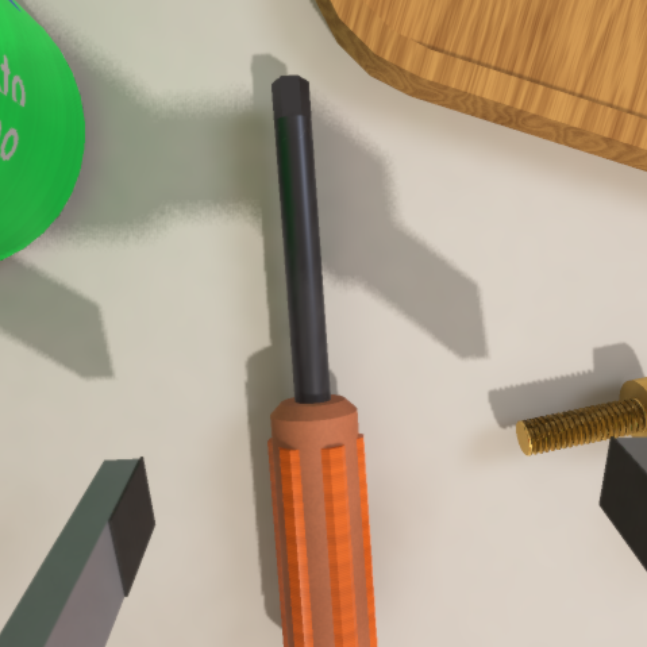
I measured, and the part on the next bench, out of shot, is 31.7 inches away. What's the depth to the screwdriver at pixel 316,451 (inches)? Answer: 5.4 inches
